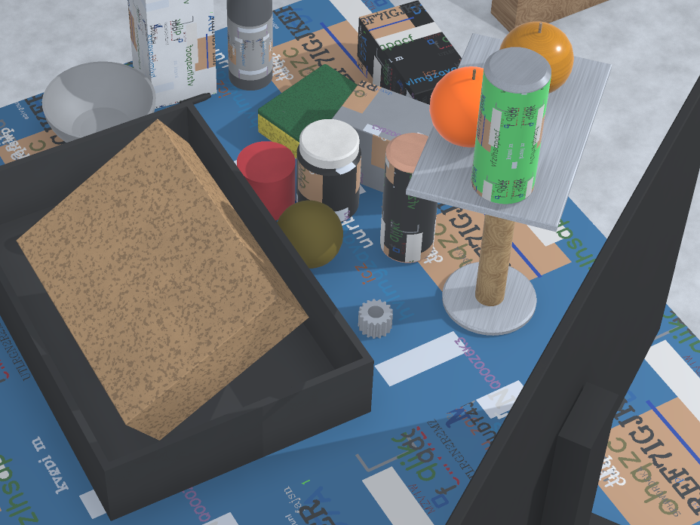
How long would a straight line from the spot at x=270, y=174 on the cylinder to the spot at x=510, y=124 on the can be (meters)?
0.4 m

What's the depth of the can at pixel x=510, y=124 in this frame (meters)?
Looks like 1.42 m.

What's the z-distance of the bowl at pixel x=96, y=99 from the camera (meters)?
1.89 m, roughly.

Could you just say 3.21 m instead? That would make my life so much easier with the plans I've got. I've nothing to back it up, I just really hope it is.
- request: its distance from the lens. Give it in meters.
Looks like 1.89 m.

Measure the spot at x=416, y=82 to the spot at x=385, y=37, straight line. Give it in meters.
The distance is about 0.08 m.

